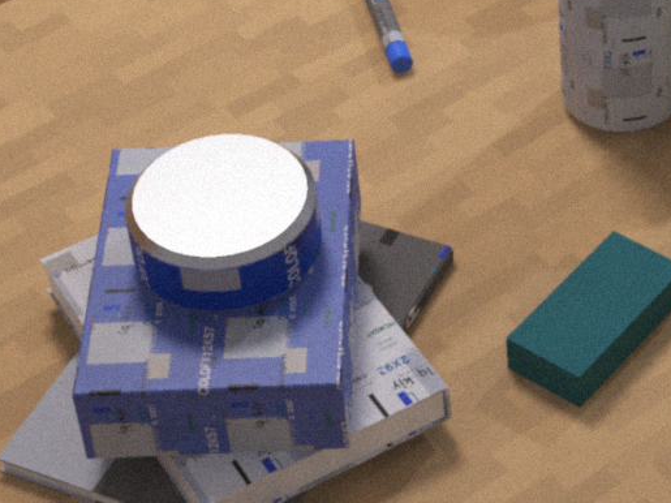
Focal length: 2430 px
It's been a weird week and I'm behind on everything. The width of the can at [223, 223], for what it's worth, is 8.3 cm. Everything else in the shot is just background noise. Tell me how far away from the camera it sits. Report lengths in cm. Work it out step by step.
Real size = 8.3 cm (given)
Opposite edges: (131, 242), (317, 204)
Size in the image = √((317 - 131)² + (242 - 204)²) = 190 px
Distance from the camera = focal length × real size / size in the image = 2430 × 8.3 / 190 = 106.2 cm
